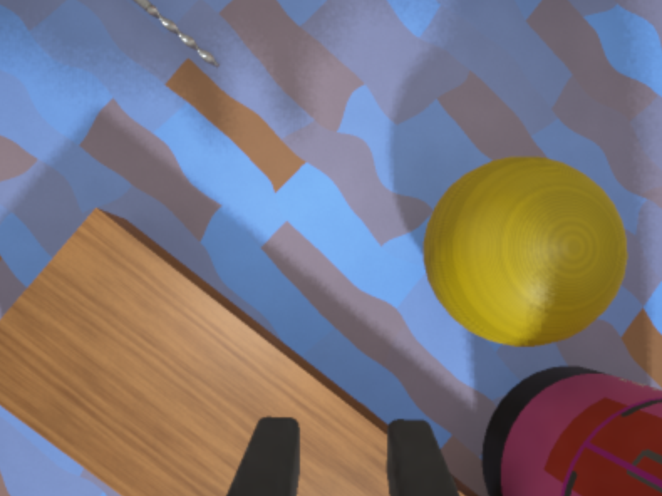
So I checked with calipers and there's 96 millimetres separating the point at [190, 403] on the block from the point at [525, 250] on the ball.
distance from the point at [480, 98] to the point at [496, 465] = 126 millimetres
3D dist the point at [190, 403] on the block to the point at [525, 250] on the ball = 96 millimetres
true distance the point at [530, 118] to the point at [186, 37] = 124 millimetres
